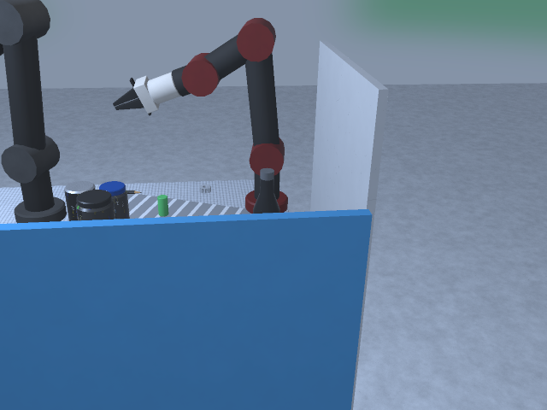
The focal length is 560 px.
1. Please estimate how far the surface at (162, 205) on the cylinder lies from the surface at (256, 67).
approx. 0.44 m
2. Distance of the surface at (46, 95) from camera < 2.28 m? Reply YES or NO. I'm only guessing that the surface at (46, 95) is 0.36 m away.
NO
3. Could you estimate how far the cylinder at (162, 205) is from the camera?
approx. 1.5 m
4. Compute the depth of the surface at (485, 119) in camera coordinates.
approx. 4.93 m
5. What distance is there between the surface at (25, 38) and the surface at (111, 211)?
approx. 0.43 m
